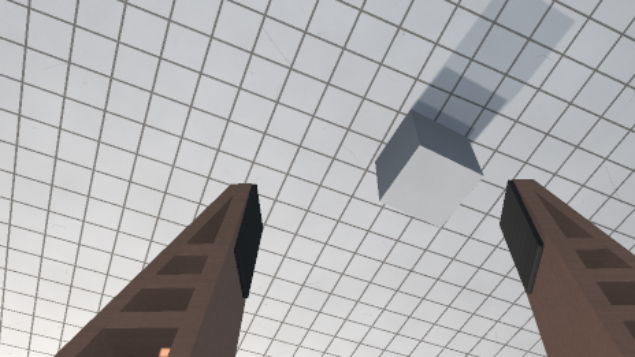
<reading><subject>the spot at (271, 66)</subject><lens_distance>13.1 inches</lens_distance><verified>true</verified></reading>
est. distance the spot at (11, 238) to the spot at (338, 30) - 12.4 inches
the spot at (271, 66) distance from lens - 13.1 inches
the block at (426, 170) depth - 12.4 inches
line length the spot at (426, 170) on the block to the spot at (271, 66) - 4.7 inches
